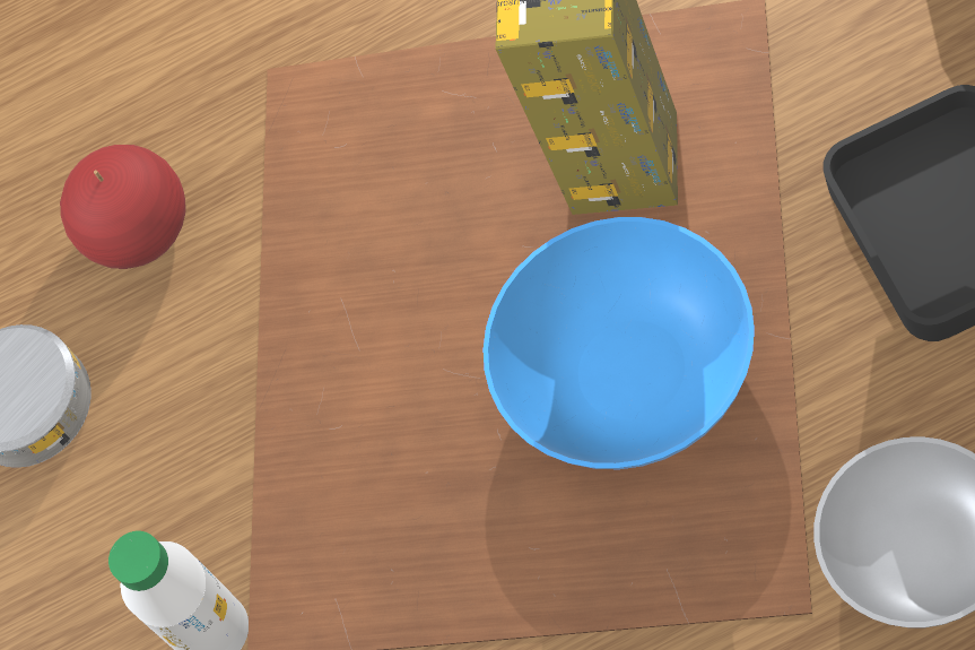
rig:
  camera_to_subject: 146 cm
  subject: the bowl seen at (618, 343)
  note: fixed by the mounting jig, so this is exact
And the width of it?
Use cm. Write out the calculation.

Distance: about 146.0 cm (from the question)
Opposite edges: (484, 343), (752, 343)
Apparent span = 752 - 484 = 268 px
Focal length: about 2490 px
True span = distance * apparent span / focal length = 146.0 * 268 / 2490 = 15.7 cm
